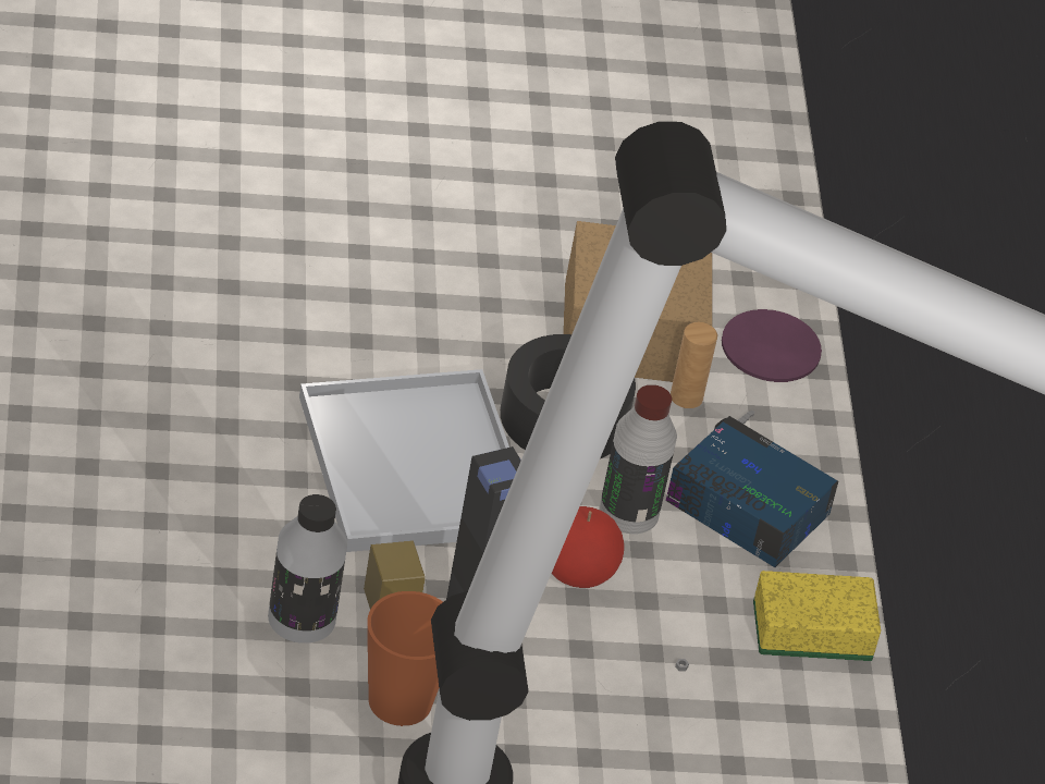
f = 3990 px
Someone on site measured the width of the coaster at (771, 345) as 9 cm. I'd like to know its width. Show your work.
Physical size = 9.0 cm, as given
There's nothing to calculate: the width is 9.0 cm.
